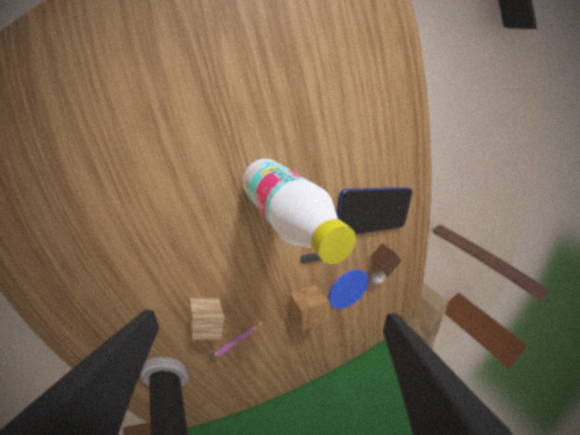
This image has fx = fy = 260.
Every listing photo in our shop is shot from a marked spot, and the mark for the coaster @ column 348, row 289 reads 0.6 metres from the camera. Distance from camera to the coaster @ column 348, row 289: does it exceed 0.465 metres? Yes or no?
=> Yes
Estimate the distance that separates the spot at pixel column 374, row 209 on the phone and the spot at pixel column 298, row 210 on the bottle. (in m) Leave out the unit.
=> 0.317
